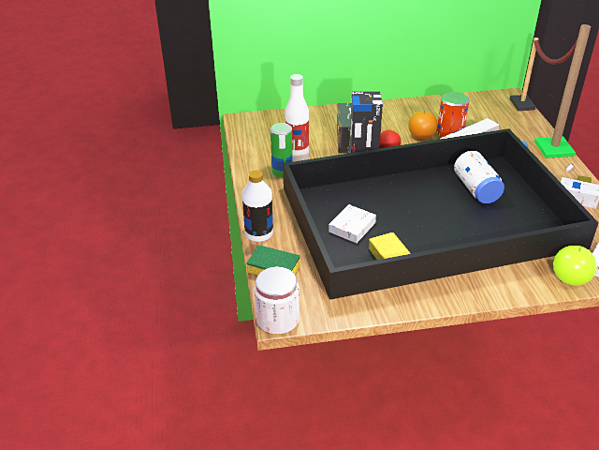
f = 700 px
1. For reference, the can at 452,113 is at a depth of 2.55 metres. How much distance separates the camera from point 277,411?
3.12 metres
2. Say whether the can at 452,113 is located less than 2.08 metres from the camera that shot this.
no
